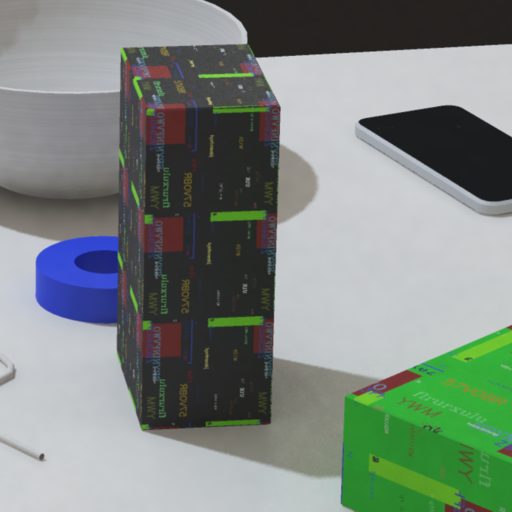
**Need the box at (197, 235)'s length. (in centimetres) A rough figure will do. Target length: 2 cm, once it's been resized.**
18 cm

